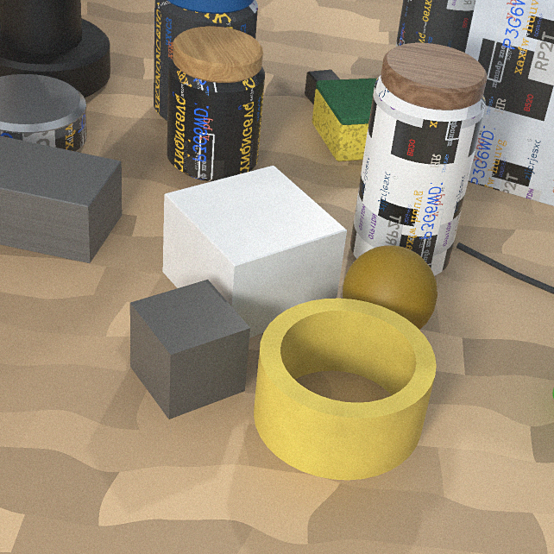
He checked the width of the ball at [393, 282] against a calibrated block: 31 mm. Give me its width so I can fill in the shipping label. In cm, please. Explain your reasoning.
Real size: about 3.1 cm (given)
There's nothing to calculate: the width is 3.1 cm.
